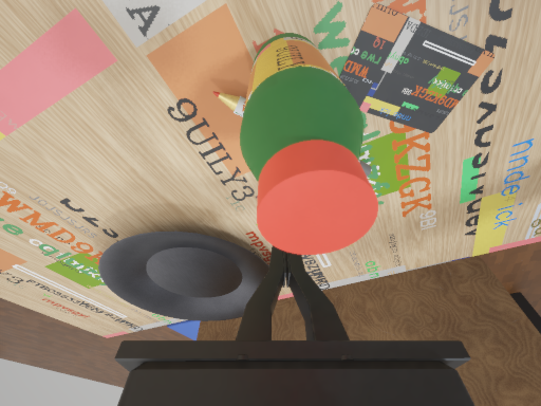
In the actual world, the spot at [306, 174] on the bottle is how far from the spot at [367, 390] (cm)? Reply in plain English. The straight-line distance between the spot at [306, 174] on the bottle and the spot at [367, 390] is 6.7 cm.
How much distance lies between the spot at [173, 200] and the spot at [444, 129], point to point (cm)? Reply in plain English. The straight-line distance between the spot at [173, 200] and the spot at [444, 129] is 23.1 cm.
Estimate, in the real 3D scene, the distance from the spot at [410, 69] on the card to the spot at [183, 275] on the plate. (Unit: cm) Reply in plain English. As the crow flies, the spot at [410, 69] on the card to the spot at [183, 275] on the plate is 30.9 cm.
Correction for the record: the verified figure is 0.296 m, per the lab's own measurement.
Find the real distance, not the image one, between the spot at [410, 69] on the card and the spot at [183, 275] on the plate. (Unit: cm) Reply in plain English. Going straight from the spot at [410, 69] on the card to the spot at [183, 275] on the plate covers 29.6 cm.
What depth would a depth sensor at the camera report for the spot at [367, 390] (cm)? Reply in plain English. The range from the camera to the spot at [367, 390] is 6.7 cm.
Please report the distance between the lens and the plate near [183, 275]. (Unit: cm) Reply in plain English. The camera sees the plate near [183, 275] at a depth of 29.4 cm.
